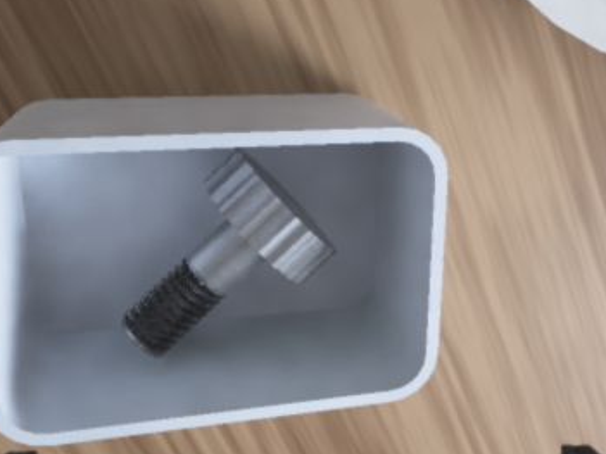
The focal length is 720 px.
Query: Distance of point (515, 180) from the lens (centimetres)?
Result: 28.6
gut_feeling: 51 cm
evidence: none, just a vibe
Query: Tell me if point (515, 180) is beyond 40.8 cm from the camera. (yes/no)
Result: No.
